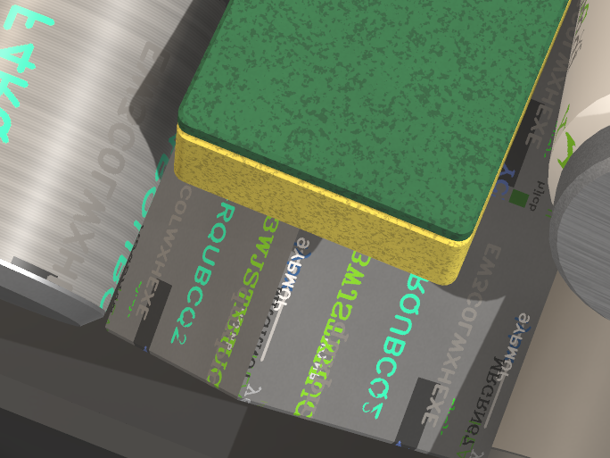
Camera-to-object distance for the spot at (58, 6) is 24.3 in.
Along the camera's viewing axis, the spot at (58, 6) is 24.3 in out.
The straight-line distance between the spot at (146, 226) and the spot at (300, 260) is 2.7 in.
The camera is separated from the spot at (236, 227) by 27.5 in.
